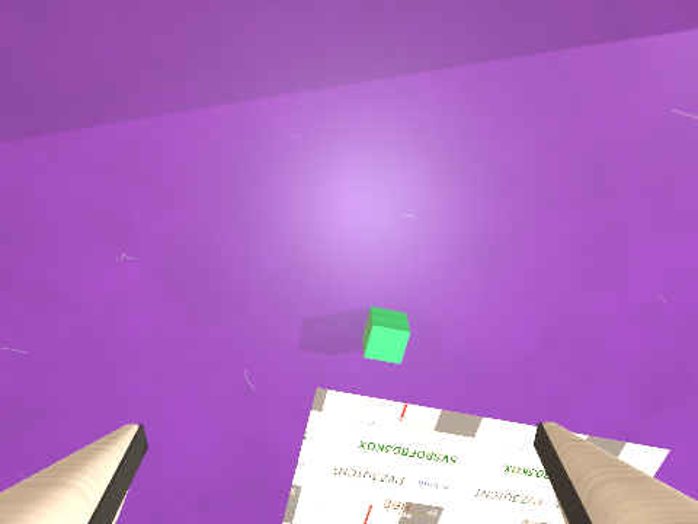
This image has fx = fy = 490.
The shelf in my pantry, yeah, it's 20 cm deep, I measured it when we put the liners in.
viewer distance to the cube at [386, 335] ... 22.8 cm.
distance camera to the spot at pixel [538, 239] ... 22.9 cm.
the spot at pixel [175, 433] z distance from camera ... 27.3 cm.
